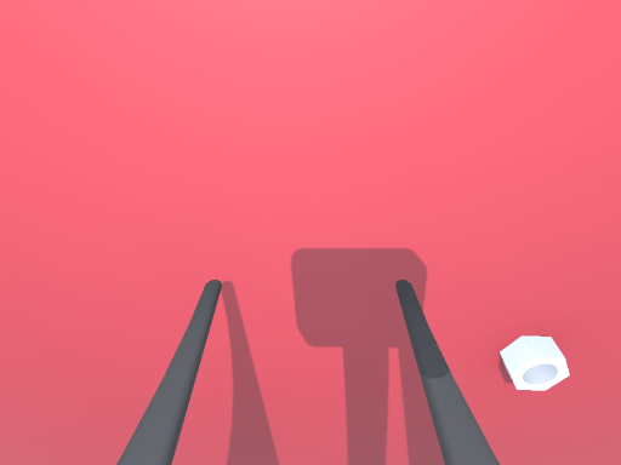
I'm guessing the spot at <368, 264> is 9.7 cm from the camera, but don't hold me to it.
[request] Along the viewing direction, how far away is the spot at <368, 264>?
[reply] ~12.6 cm.
